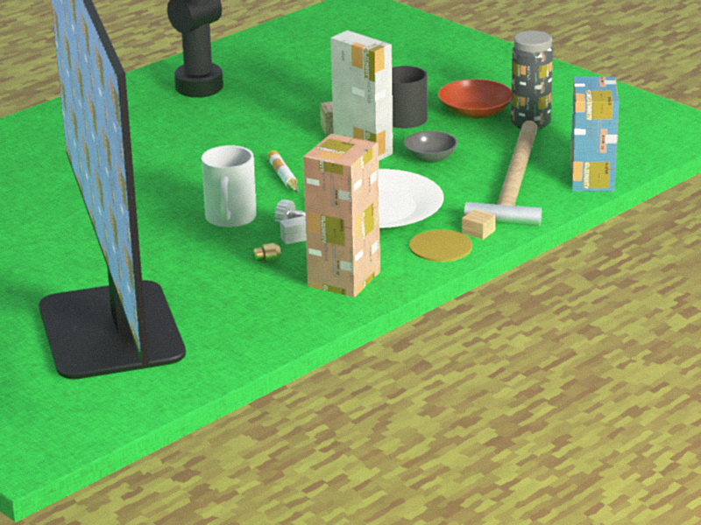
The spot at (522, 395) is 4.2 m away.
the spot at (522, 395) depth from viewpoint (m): 4.2
